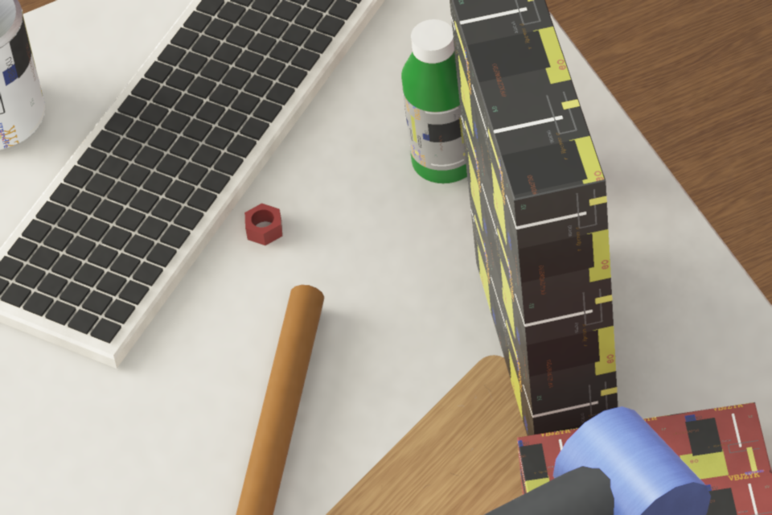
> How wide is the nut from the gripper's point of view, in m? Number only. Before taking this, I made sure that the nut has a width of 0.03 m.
0.03
